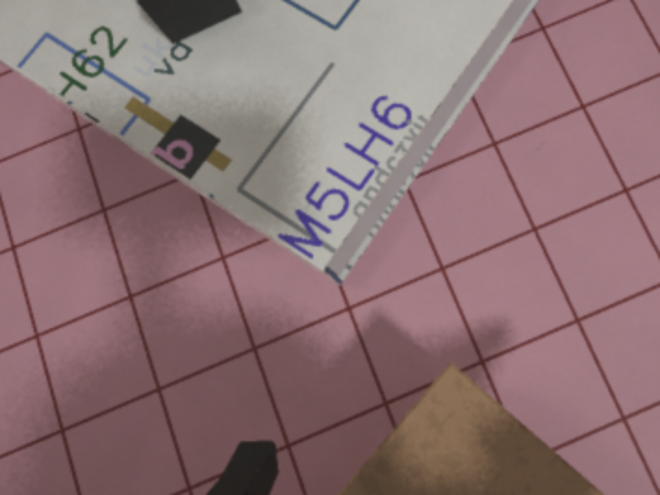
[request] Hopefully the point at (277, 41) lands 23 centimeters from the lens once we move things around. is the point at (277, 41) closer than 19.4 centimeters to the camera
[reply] no
